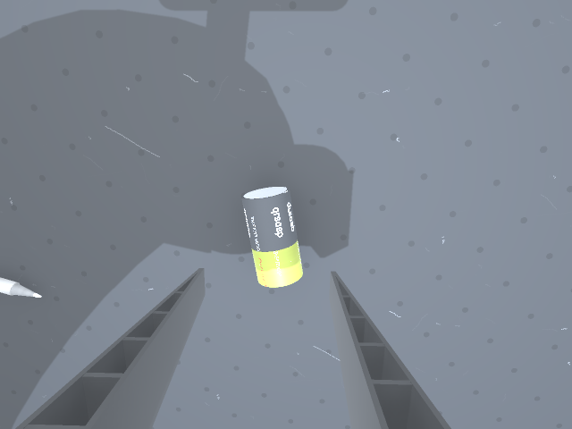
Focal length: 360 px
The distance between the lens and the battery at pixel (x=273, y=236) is 19 centimeters.
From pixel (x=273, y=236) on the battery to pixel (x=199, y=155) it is 6 centimeters.
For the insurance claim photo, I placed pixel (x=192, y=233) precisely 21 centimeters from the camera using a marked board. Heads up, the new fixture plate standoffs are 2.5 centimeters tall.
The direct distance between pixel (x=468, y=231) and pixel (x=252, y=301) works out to 13 centimeters.
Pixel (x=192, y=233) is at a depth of 21 centimeters.
